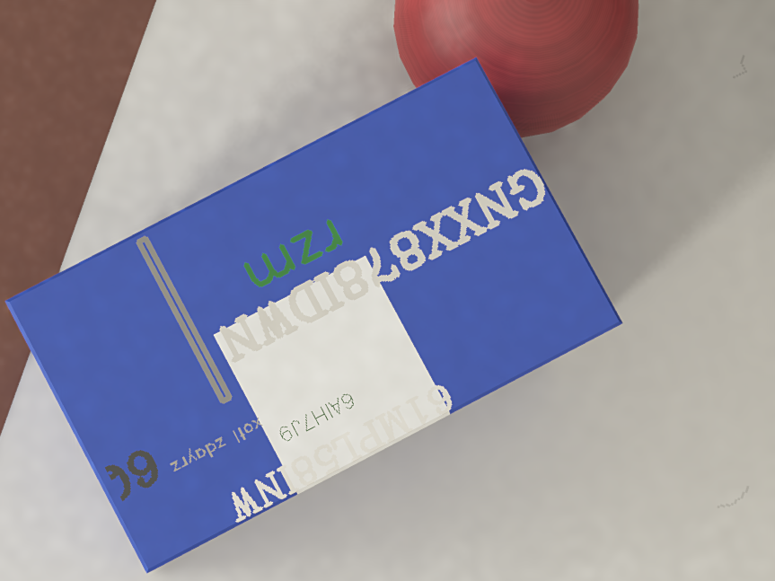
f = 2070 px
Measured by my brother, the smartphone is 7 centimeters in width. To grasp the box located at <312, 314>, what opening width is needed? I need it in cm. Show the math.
Distance from the camera ~ 47.2 cm
Edge pixels: (244, 177), (384, 448)
Apparent span = sqrt((384 - 244)**2 + (448 - 177)**2) = 305 px
Real span = distance from the camera * apparent span / focal length = 47.2 * 305 / 2070 = 7.0 cm
